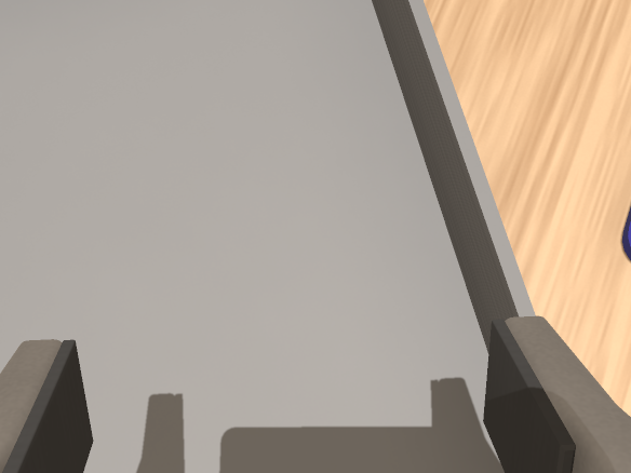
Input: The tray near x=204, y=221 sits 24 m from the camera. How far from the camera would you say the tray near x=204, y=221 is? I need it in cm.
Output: Roughly 24.2 centimeters. The 24 m figure must have the wrong number or unit.
